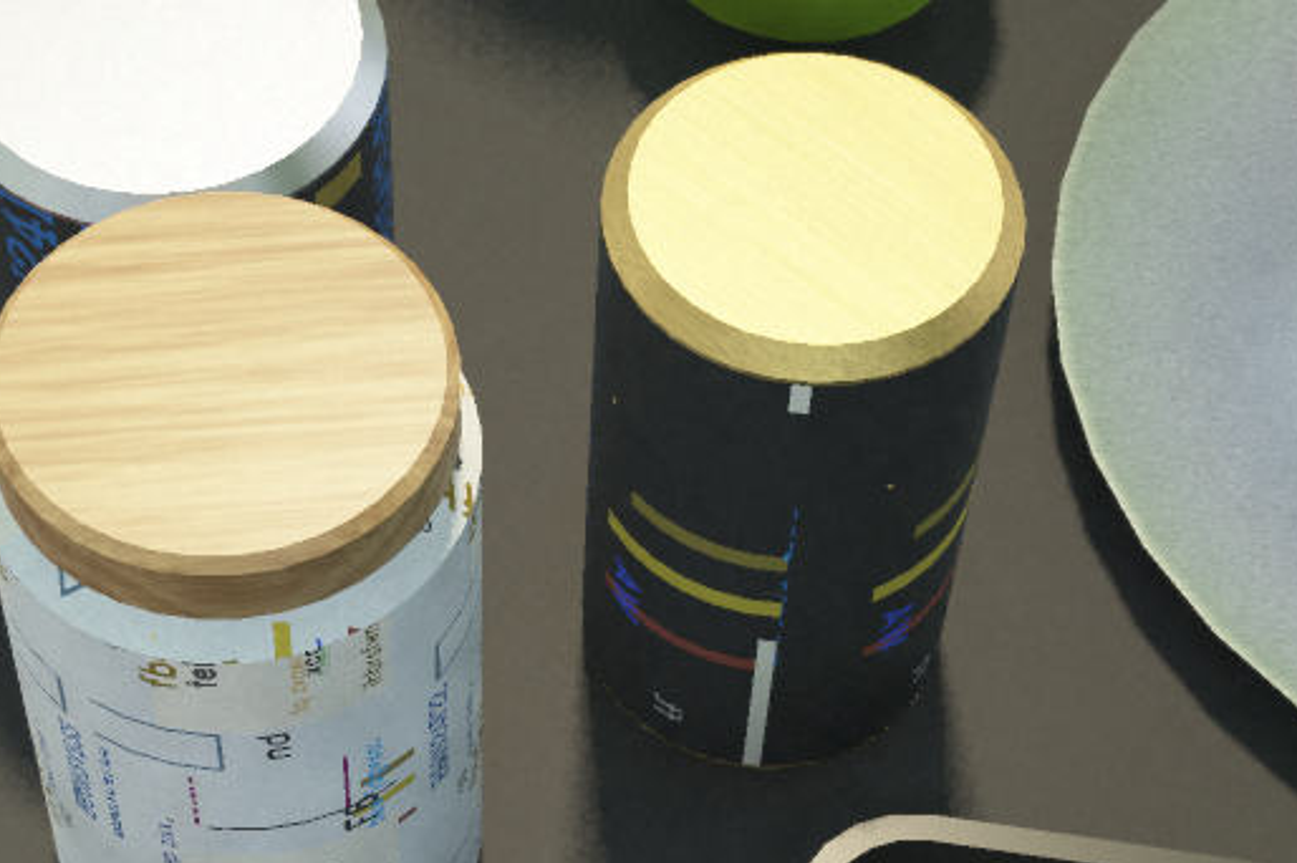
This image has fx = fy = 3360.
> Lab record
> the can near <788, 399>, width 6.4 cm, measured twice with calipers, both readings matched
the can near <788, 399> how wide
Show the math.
Real size = 6.4 cm (your figure)
No estimate is needed, so the answer is 6.4 cm.
